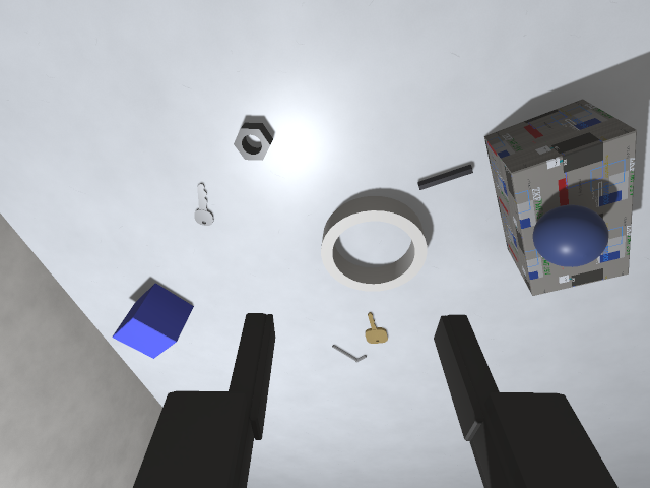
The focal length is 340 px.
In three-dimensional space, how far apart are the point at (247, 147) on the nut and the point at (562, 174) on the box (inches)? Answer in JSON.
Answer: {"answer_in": 8.9}
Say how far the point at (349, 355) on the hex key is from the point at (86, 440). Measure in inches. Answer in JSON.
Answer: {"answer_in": 20}
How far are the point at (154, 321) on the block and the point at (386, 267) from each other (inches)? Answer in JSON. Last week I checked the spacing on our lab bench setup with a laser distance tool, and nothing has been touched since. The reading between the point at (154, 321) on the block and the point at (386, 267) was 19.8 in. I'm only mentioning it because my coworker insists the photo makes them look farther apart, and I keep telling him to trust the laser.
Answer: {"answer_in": 19.8}
